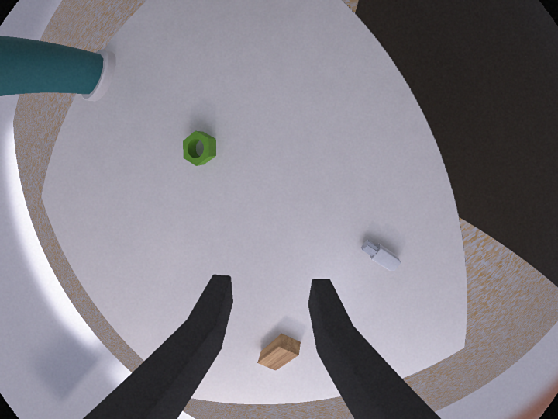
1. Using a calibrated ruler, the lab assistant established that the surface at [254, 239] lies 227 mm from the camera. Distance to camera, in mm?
Depth: 227 mm.
